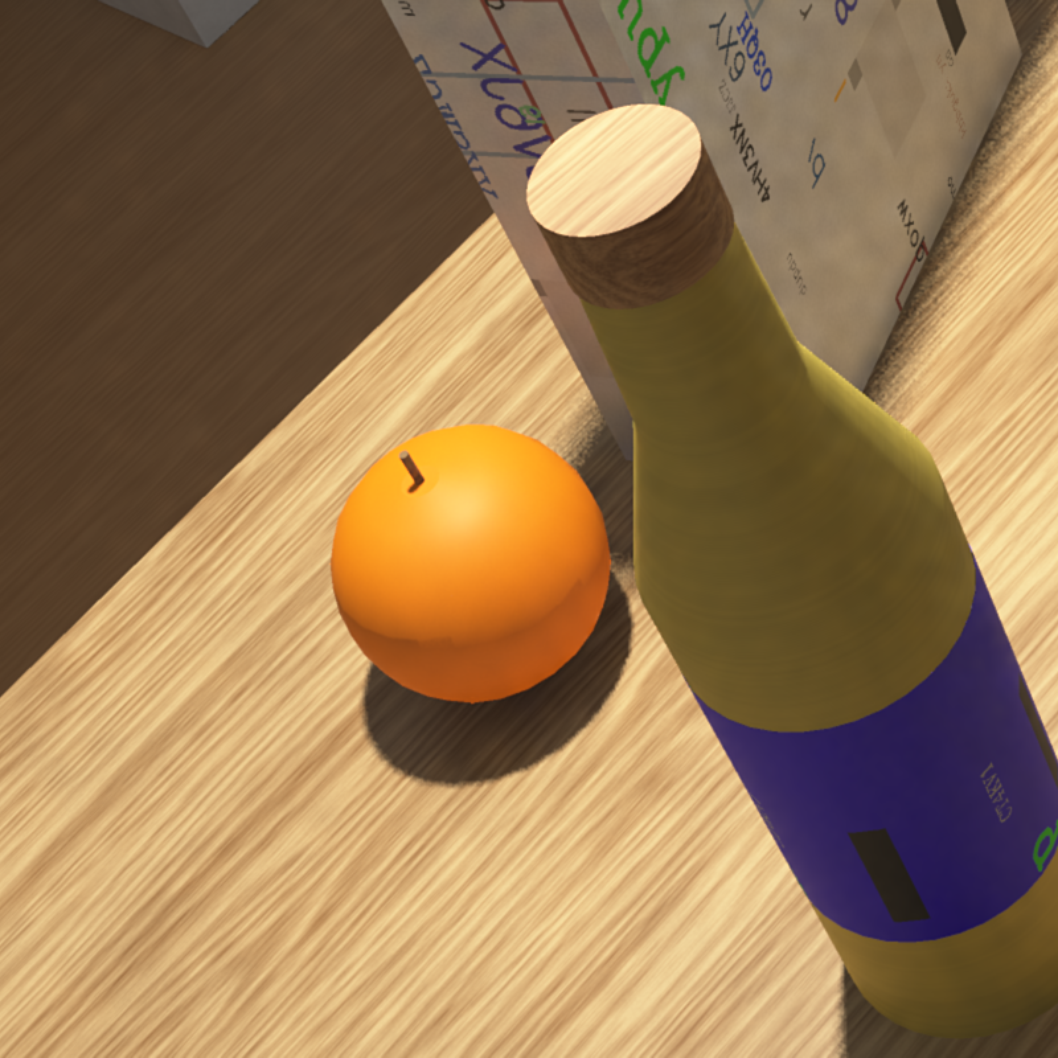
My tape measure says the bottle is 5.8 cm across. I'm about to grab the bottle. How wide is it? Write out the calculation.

True size = 5.8 cm (your figure)
Answer: 5.8 cm
